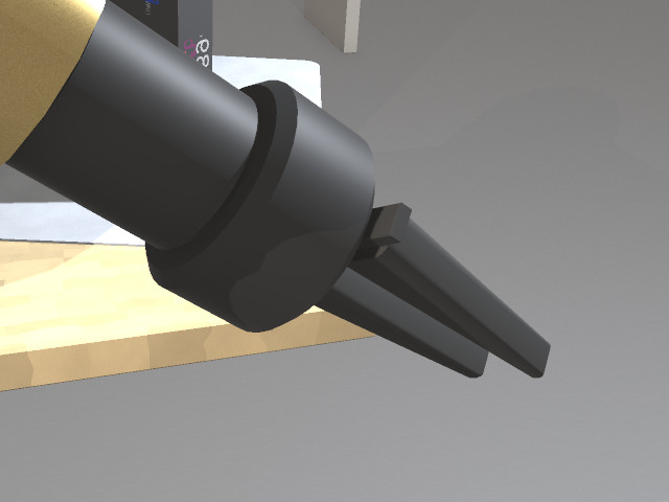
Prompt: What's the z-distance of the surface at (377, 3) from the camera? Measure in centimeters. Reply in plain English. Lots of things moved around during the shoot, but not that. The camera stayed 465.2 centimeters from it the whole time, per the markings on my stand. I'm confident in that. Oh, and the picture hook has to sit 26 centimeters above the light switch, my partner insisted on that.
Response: It's 465.2 centimeters.

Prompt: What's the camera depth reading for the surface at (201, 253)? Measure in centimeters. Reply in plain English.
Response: It's 44.9 centimeters away.

